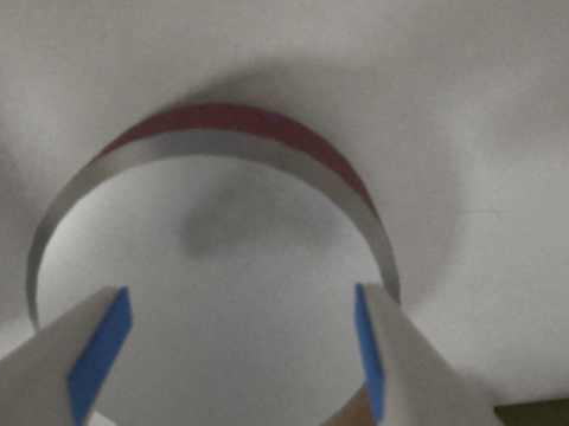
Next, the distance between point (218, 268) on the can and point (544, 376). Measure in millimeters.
116 millimetres.
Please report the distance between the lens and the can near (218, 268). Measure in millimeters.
119 millimetres.
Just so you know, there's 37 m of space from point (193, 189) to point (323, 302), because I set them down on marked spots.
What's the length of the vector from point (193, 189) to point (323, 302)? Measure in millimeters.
That 37 m doesn't fit this picture. I'd estimate 37 millimetres.
